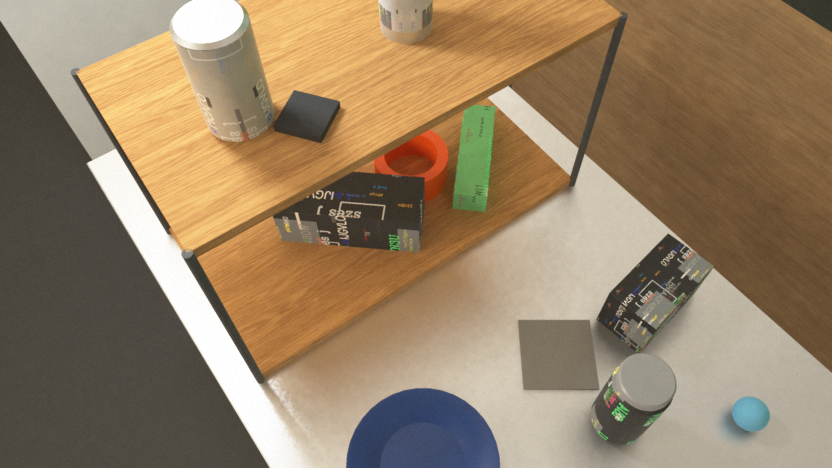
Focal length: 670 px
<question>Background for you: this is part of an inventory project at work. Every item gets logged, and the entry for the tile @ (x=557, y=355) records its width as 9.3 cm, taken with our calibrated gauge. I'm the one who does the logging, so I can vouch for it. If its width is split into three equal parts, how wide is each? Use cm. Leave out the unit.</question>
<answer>3.1</answer>
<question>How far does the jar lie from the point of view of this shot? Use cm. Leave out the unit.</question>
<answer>68.8</answer>
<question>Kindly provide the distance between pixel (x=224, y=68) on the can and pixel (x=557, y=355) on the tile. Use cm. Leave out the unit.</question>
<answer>53.2</answer>
